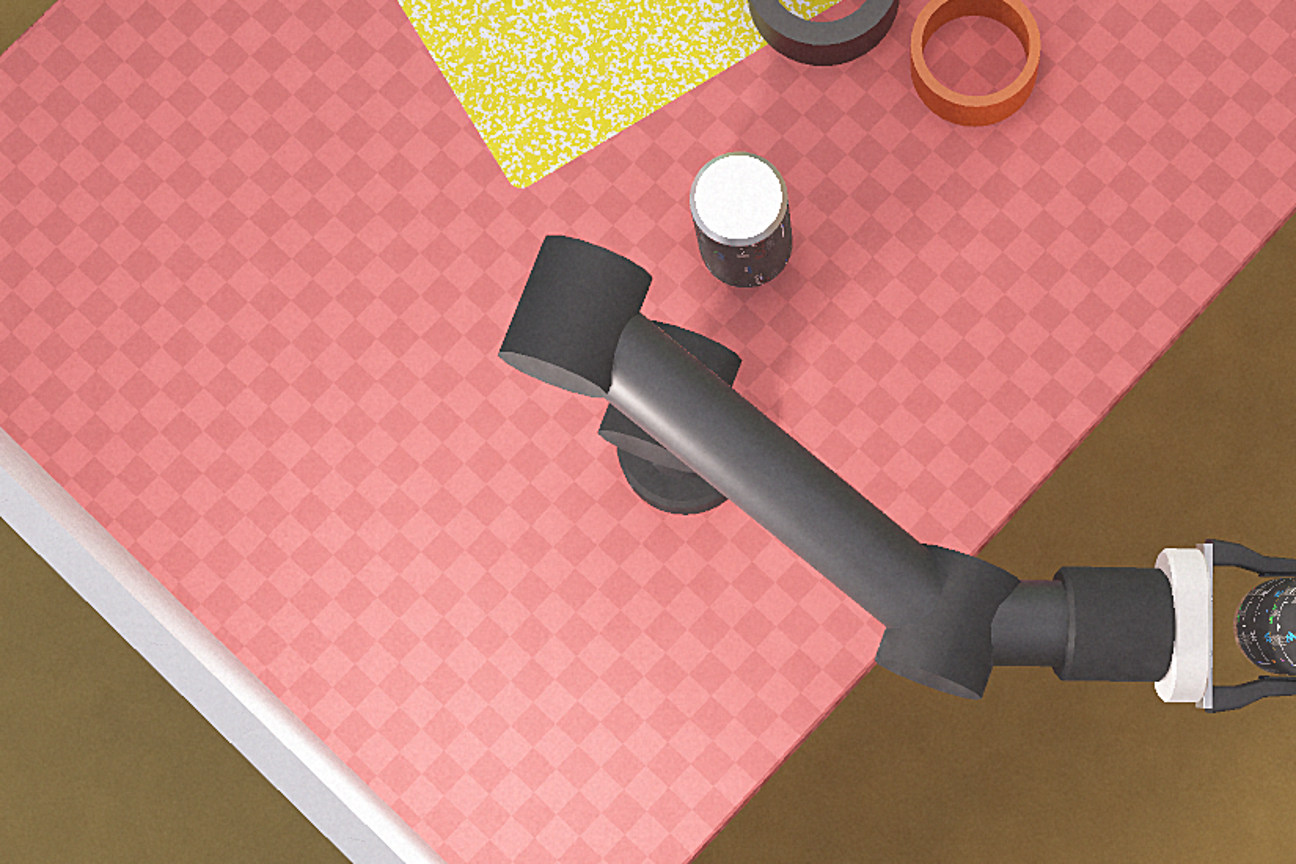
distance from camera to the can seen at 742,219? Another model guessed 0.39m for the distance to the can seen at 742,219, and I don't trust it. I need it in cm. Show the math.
True size ≈ 6.4 cm
Edge pixels: (695, 227), (789, 211)
Apparent size = √((789 − 695)² + (227 − 211)²) = 95 px
Focal length ≈ 3230 px
Distance from the camera = focal length × true size ÷ apparent size = 3230 × 6.4 ÷ 95 = 217.6 cm
